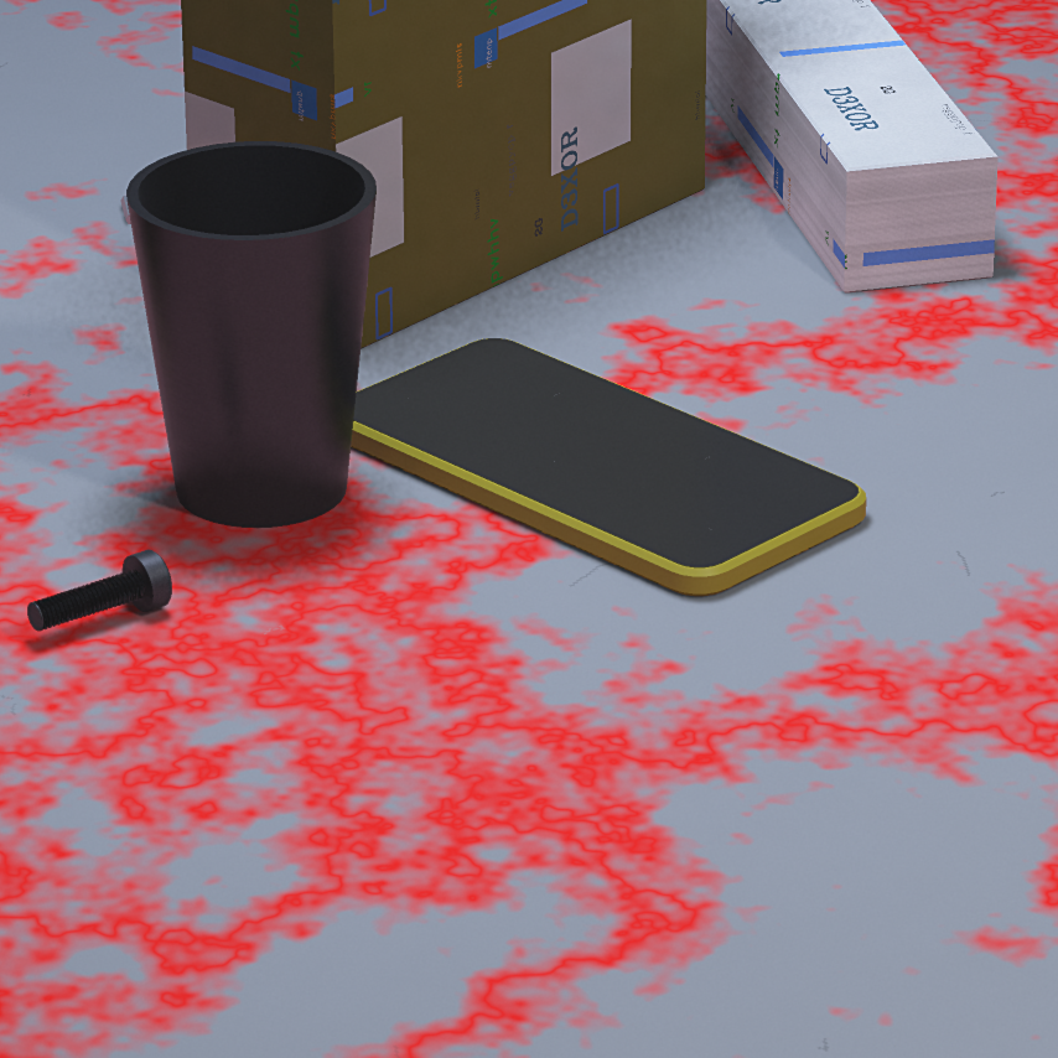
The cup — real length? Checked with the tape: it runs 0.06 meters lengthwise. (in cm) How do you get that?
Actual span = 6.0 cm, as given
So the length is 6.0 cm.
